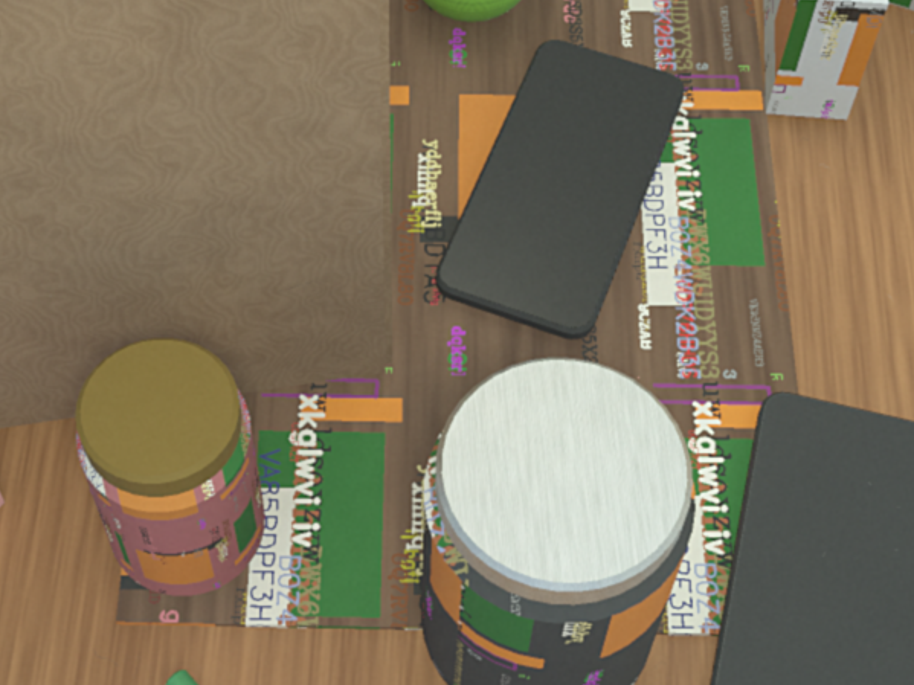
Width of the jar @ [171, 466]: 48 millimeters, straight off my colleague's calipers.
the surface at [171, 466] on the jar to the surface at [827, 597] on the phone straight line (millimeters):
214
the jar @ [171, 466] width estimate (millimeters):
48
